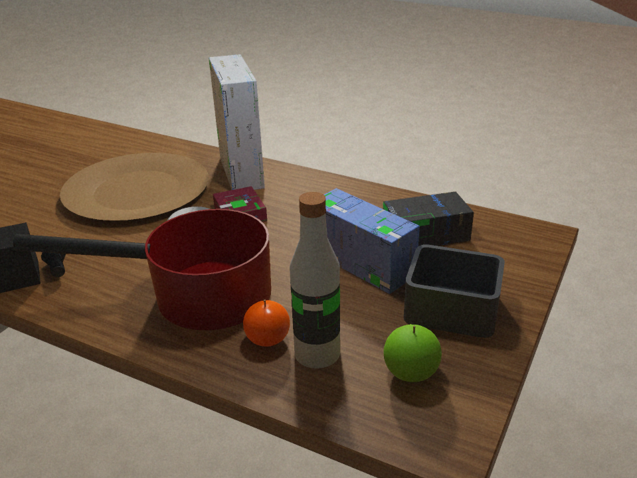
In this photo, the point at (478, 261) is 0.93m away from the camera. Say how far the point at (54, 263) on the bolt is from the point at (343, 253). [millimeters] 435 mm.
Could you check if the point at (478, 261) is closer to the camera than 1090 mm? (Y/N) Y.
